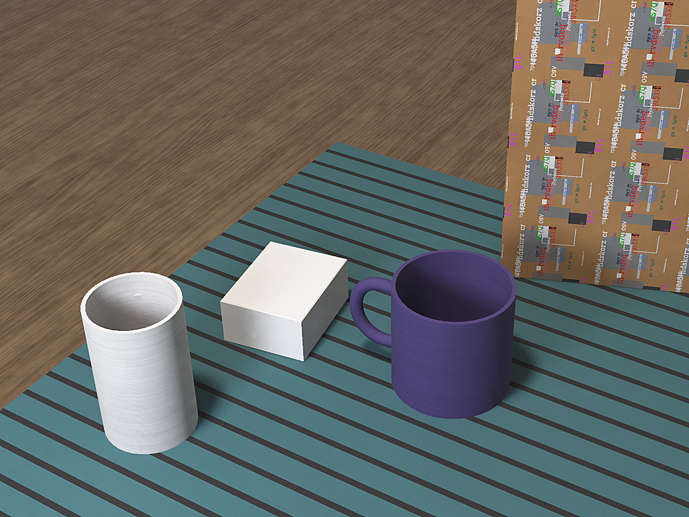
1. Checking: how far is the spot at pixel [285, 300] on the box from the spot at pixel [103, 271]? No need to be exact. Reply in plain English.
The Euclidean distance from the spot at pixel [285, 300] on the box to the spot at pixel [103, 271] measures 1.69 metres.
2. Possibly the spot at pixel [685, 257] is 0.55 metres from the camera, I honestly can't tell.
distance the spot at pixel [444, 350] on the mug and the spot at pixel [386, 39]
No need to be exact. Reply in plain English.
The straight-line distance between the spot at pixel [444, 350] on the mug and the spot at pixel [386, 39] is 2.72 metres.
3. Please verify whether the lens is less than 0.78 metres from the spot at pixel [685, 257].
No
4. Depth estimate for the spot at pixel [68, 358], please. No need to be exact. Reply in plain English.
The spot at pixel [68, 358] sits 0.9 metres from the camera.
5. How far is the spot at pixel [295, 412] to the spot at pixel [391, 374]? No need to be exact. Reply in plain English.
The segment joining the spot at pixel [295, 412] and the spot at pixel [391, 374] has a length of 0.08 metres.
